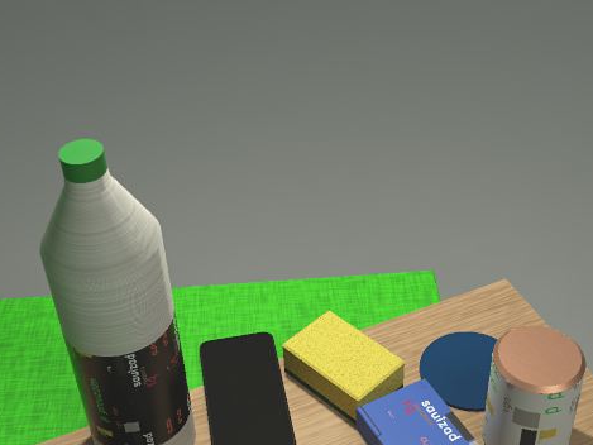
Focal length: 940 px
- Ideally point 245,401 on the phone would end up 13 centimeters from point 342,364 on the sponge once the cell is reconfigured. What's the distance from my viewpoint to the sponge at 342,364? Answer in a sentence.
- The sponge at 342,364 is at a depth of 84.8 centimeters.
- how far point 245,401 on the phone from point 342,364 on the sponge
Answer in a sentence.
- The distance from point 245,401 on the phone to point 342,364 on the sponge is 9.4 centimeters.
